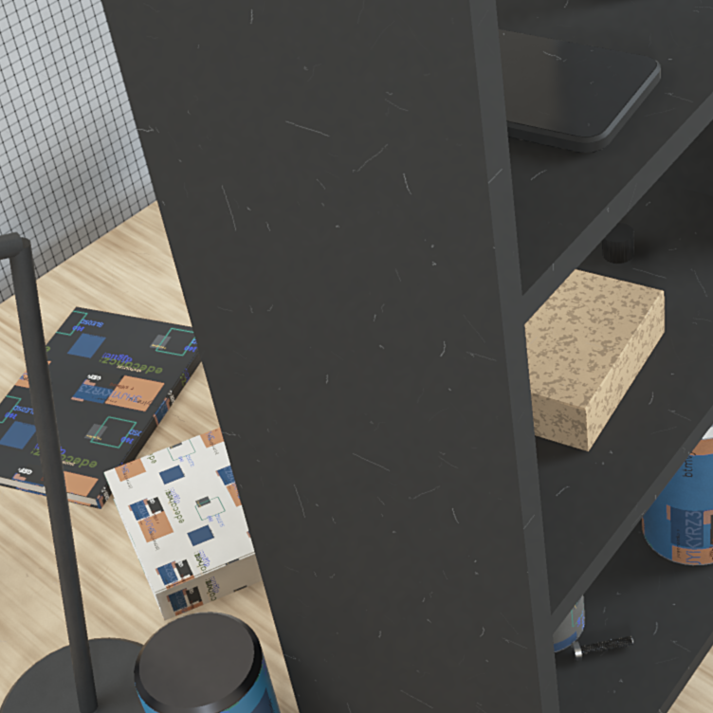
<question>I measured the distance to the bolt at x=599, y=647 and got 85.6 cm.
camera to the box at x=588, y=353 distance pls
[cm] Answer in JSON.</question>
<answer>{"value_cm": 74}</answer>
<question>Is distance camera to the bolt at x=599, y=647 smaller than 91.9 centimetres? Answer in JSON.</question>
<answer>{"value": true}</answer>
